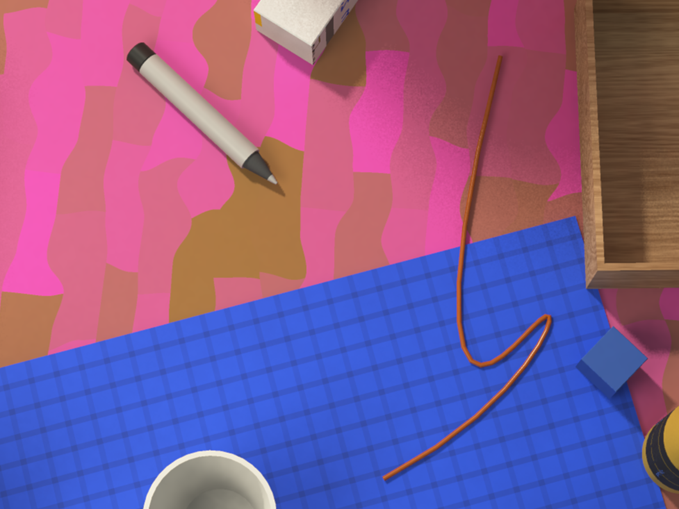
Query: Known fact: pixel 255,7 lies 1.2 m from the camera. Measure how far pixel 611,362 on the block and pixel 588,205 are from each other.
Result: It comes to 0.103 m.
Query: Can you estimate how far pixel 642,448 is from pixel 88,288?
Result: I get 0.374 m.
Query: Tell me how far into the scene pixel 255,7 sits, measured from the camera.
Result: You said it's 1.2 m.
